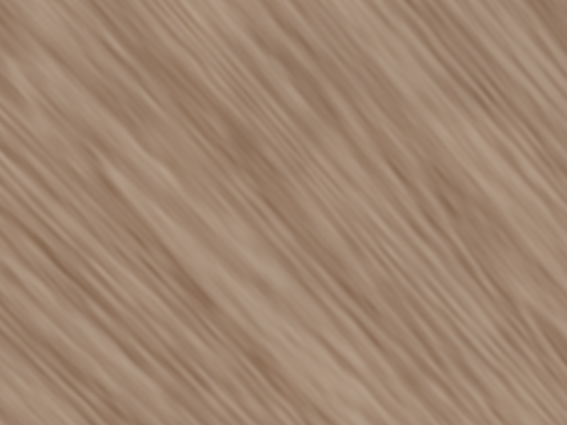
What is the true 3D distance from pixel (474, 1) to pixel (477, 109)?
approximately 3.5cm

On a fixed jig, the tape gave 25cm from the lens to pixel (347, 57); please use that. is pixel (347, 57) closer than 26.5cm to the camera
yes

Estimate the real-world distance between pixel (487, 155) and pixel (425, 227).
approximately 3.3cm

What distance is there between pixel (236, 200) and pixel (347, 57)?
approximately 6.3cm

